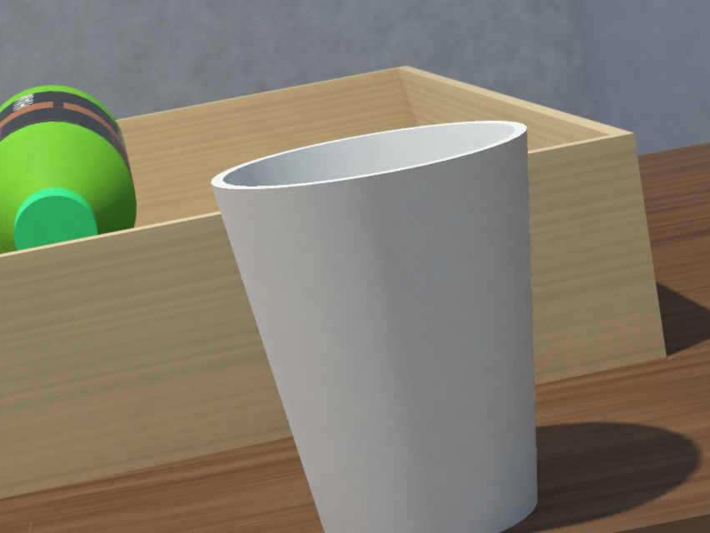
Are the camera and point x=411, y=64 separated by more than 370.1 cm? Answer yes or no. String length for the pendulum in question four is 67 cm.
yes
